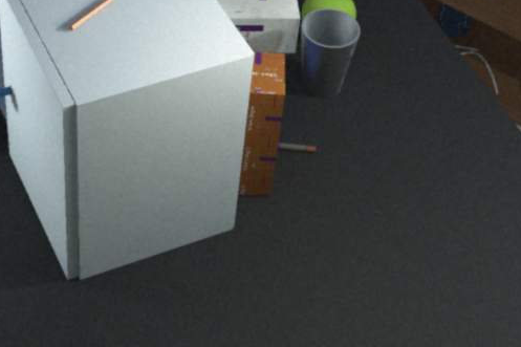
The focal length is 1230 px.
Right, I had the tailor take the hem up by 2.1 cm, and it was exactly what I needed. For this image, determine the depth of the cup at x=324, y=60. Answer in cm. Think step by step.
Physical size ≈ 6.7 cm
Endpoints: (302, 53), (352, 53)
Apparent size = 352 − 302 = 50 px
Depth = focal length × physical size / apparent size = 1230 × 6.7 / 50 = 164.8 cm
